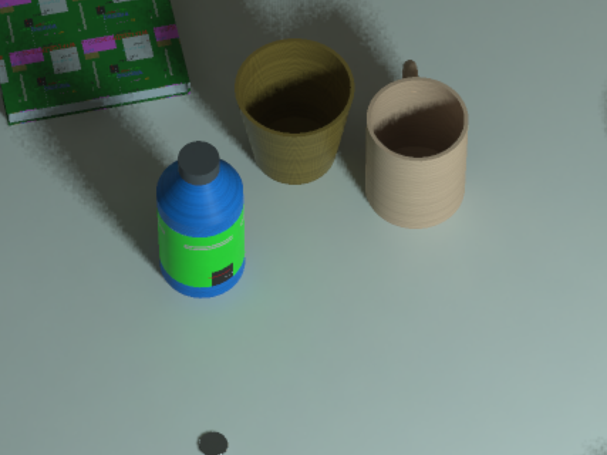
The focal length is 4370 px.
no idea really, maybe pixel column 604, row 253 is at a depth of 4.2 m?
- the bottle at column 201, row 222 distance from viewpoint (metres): 3.15
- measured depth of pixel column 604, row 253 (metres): 3.26
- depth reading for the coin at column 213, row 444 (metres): 3.16
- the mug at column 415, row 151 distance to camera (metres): 3.3
